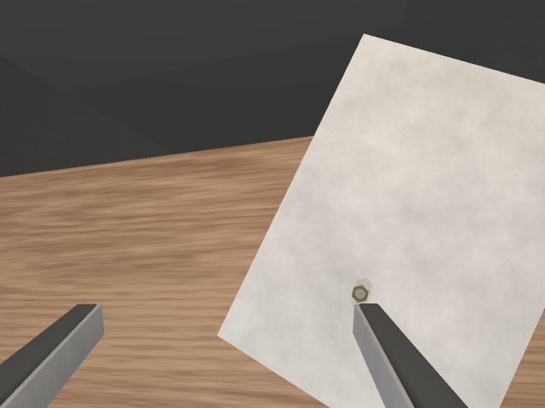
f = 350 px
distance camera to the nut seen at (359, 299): 36.8 centimetres
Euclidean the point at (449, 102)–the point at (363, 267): 20.7 centimetres
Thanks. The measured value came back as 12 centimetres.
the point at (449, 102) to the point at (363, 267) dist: 12 centimetres
